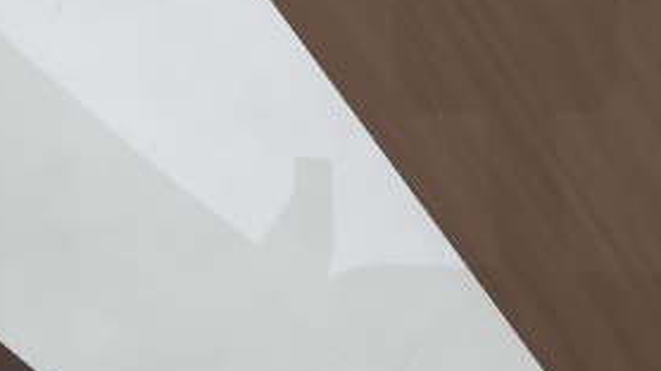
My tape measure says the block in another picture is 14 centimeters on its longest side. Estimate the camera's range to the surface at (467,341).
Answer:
About 33 centimeters.
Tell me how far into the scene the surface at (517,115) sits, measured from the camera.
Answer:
30 centimeters.
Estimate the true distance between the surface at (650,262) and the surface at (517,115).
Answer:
approx 6 centimeters
